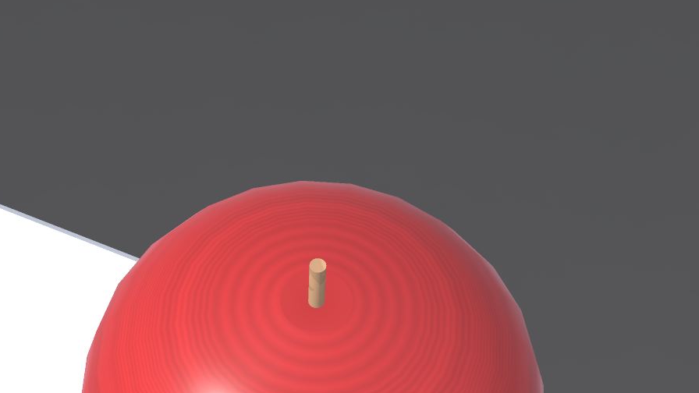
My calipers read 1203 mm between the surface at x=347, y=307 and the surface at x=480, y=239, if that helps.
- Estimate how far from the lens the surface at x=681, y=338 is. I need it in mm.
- 1540 mm from the camera.
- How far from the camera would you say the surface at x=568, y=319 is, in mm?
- It's 1546 mm away.
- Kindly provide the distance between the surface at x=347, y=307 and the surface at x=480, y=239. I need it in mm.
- From what you told me, 1203 mm.
